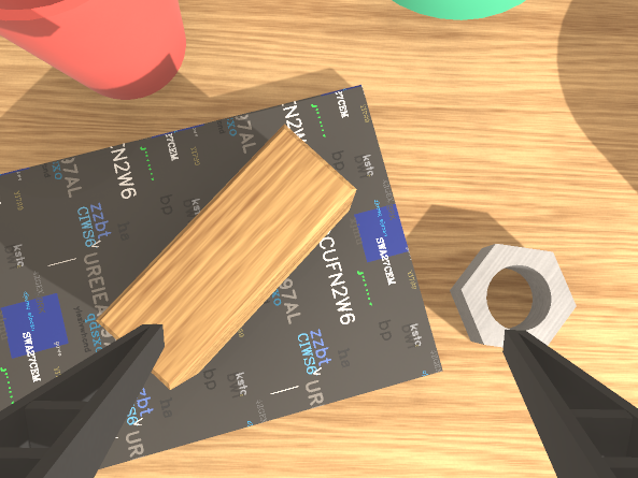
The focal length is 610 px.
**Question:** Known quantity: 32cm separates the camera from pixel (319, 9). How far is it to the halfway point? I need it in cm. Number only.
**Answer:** 16

